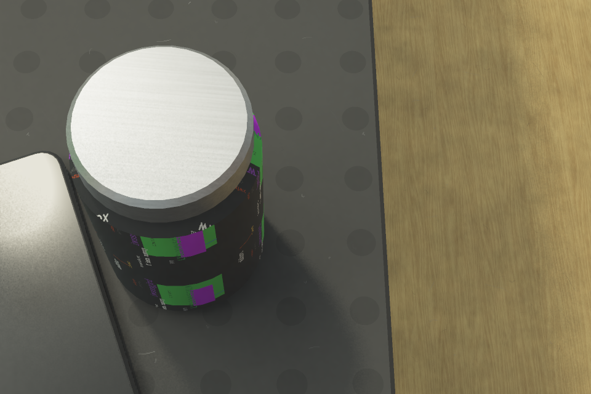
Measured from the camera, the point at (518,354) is 50.7 inches away.
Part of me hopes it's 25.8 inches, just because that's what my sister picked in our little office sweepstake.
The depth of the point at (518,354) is 50.7 inches.
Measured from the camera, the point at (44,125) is 16.3 inches away.
